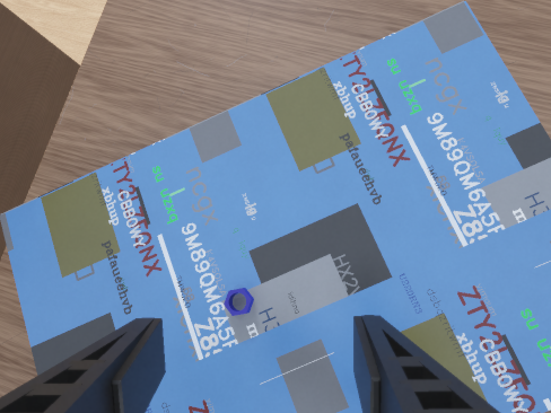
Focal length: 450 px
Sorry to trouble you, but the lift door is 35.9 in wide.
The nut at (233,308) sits 7 in from the camera.
